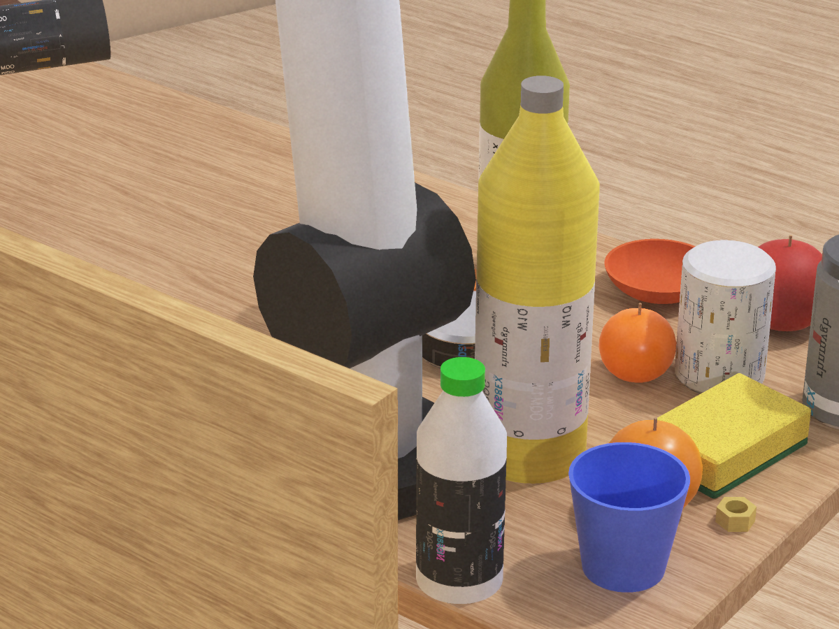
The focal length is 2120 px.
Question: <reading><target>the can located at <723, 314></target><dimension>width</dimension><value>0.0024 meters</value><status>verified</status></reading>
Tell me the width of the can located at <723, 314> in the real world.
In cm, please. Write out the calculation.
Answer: 0.0024 meters can't be right, so I'll go by the picture.
Distance from the camera ≈ 170.2 cm
Opposite edges: (679, 314), (769, 321)
Size in pixels = √((769 − 679)² + (321 − 314)²) = 90 px
True size = distance from the camera × size in pixels / focal length = 170.2 × 90 / 2120 = 7.2 cm
